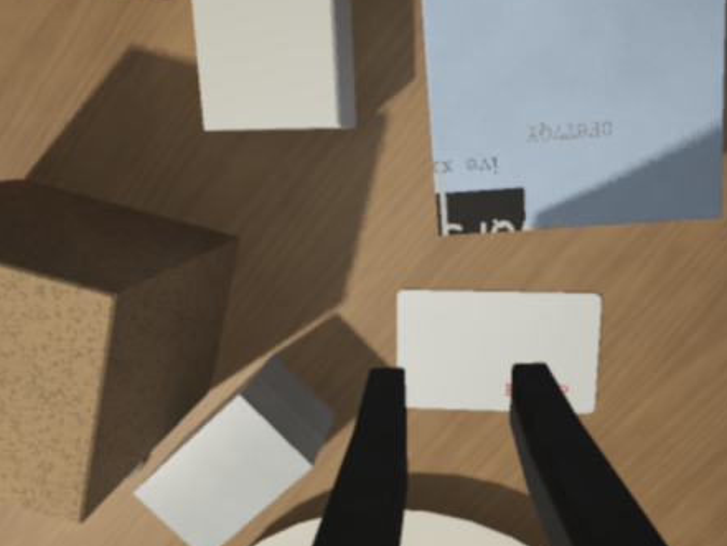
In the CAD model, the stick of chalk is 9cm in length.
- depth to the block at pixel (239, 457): 22cm
